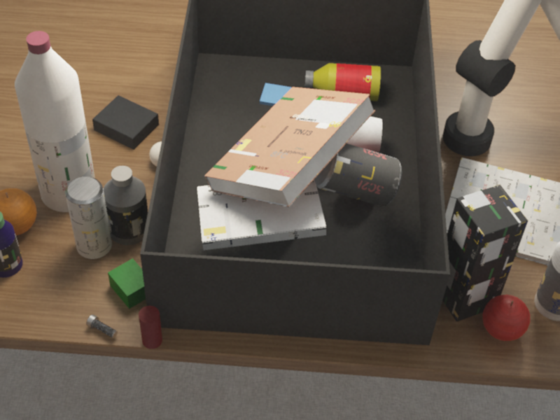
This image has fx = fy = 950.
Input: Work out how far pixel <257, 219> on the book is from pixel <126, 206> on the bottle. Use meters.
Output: about 0.2 m
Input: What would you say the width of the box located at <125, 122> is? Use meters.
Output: about 0.09 m
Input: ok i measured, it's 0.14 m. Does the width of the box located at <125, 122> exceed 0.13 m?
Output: yes
